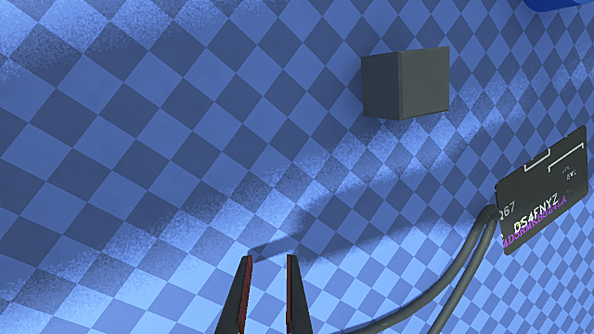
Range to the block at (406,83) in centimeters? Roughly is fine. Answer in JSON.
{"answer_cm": 12}

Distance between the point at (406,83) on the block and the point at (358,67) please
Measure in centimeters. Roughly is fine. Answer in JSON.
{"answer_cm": 3}

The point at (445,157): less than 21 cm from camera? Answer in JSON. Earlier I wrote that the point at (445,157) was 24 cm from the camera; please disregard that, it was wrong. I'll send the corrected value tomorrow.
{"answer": true}

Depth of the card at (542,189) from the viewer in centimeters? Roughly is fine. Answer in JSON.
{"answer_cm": 21}

